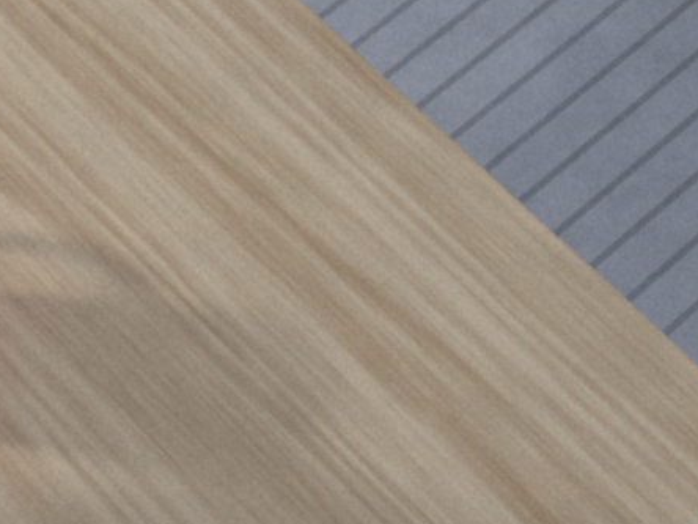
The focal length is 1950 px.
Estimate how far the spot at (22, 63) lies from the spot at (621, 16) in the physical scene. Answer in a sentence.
A string stretched from the spot at (621, 16) to the spot at (22, 63) would measure 106.2cm.
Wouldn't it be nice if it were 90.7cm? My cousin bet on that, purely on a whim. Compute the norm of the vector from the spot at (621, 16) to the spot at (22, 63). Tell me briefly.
Straight-line distance, the spot at (621, 16) to the spot at (22, 63): 106.2cm.
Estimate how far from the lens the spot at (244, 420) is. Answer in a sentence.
The z-distance from the camera to the spot at (244, 420) is 99.6cm.
